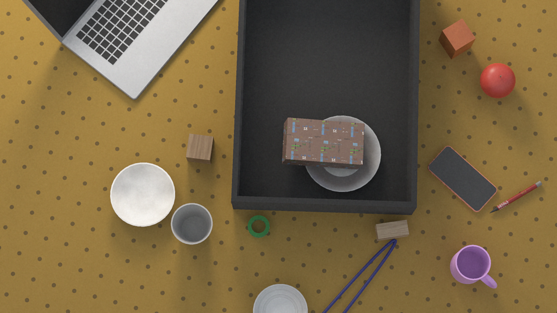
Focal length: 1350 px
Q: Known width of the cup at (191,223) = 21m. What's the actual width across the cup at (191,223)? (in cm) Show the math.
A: 21m can't be right, so I'll go by the picture.
Depth ≈ 296.7 cm
Edges: (171, 223), (212, 223)
Size in the image = 212 - 171 = 41 px
True size = depth · size in the image / focal length = 296.7 · 41 / 1350 = 9.0 cm
